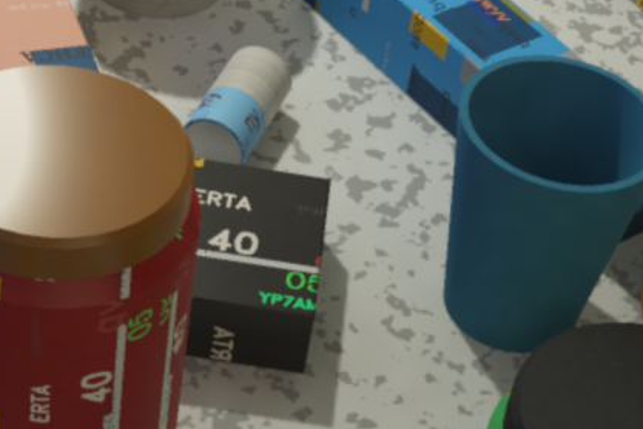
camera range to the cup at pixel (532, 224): 58 cm.
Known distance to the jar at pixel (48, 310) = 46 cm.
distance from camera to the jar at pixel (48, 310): 46 cm.
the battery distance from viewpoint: 67 cm.
